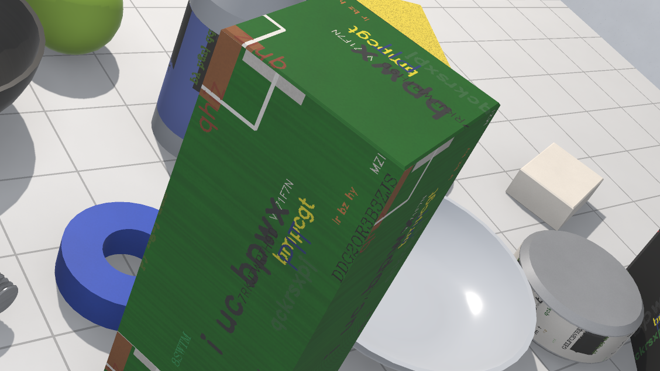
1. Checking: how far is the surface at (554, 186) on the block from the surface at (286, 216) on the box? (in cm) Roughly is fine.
around 38 cm
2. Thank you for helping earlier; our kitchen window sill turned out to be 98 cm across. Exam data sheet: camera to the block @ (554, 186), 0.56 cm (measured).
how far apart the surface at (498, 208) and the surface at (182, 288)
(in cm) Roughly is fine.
around 34 cm
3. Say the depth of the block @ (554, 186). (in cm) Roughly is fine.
About 63 cm, going by the photo. Is 0.56 cm a typo?
